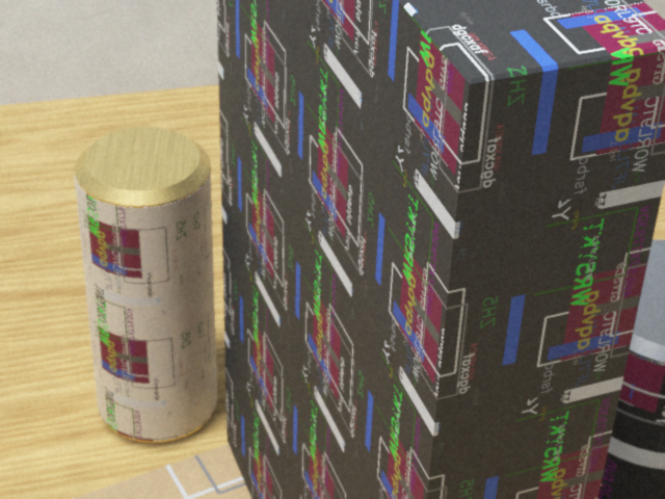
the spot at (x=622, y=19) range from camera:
31.6 centimetres.
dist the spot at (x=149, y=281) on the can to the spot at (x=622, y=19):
28 centimetres.
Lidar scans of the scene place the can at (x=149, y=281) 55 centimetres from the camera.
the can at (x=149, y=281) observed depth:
55 centimetres.
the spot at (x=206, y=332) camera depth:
58.5 centimetres.
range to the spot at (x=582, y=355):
35.8 centimetres.
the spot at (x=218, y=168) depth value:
77.8 centimetres.
